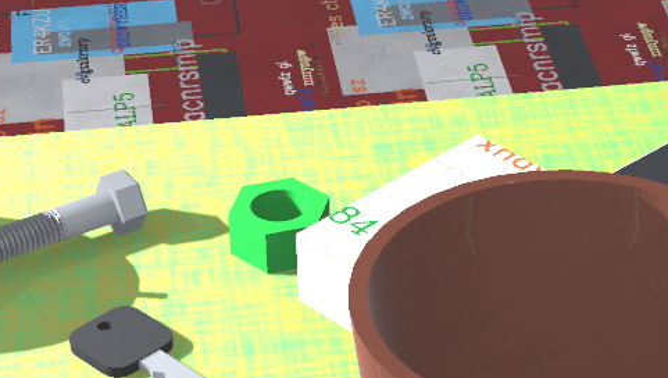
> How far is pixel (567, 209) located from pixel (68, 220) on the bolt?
29.3 cm
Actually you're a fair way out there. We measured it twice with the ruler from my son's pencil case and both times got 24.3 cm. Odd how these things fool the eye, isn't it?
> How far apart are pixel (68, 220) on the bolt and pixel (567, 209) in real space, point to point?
24.3 cm
